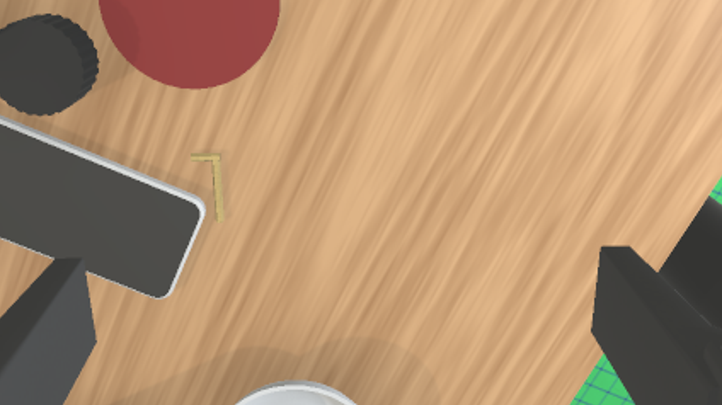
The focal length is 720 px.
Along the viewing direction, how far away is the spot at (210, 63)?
38 cm.
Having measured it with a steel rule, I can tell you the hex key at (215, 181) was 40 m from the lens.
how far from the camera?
I think there's been a mix-up: it looks like 40 cm, not 40 m.
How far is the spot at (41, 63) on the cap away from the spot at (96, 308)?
16 cm.
